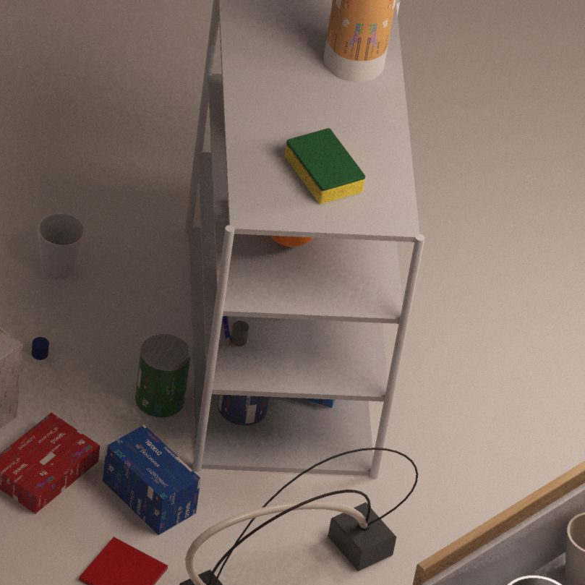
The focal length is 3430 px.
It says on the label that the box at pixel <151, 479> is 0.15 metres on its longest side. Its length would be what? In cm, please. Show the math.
Real span ~ 15.0 cm, as given
Answer: 15.0 cm
